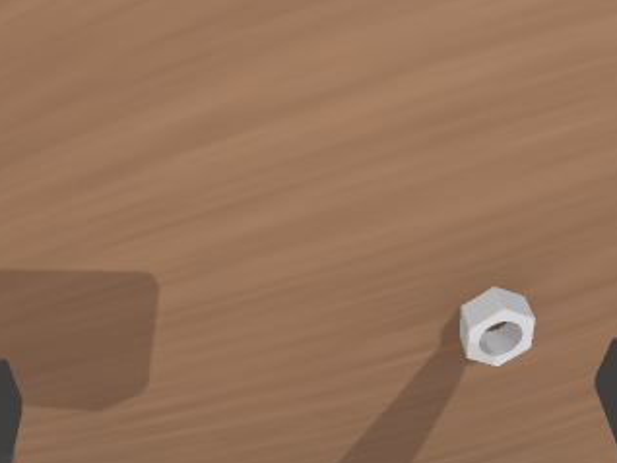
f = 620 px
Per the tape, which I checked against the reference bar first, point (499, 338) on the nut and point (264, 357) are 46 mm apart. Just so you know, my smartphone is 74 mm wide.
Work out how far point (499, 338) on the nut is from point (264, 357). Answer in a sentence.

The answer is 46 mm.

